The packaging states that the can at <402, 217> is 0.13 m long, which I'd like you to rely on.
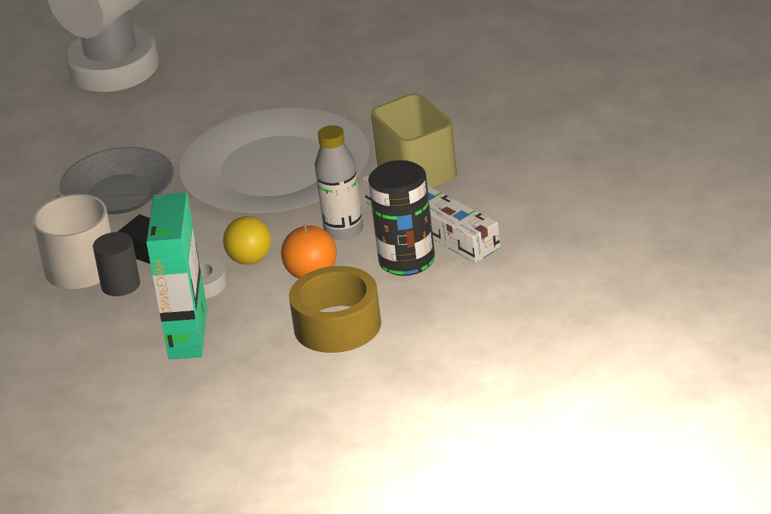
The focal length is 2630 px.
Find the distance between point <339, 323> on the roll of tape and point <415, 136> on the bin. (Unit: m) The 3D distance between point <339, 323> on the roll of tape and point <415, 136> on the bin comes to 0.41 m.
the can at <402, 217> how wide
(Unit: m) The width across the can at <402, 217> works out to 0.06 m.
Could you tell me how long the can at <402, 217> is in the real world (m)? The span of the can at <402, 217> along its longest direction is 0.13 m.
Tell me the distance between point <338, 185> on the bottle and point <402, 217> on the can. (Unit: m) The segment joining point <338, 185> on the bottle and point <402, 217> on the can has a length of 0.11 m.
